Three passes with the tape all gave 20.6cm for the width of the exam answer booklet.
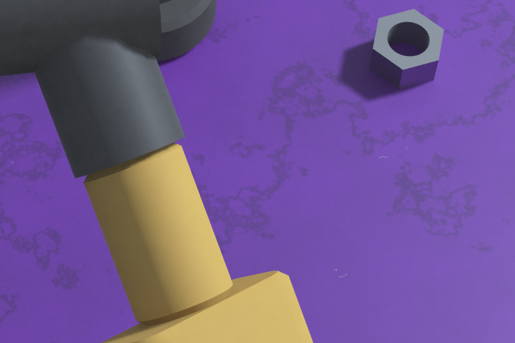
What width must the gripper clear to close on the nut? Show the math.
Depth ~ 97.9 cm
Endpoints: (373, 43), (439, 55)
Size in pixels = sqrt((439 - 373)**2 + (55 - 43)**2) = 67 px
Focal length ~ 1690 px
Physical size = depth * size in pixels / focal length = 97.9 * 67 / 1690 = 3.9 cm
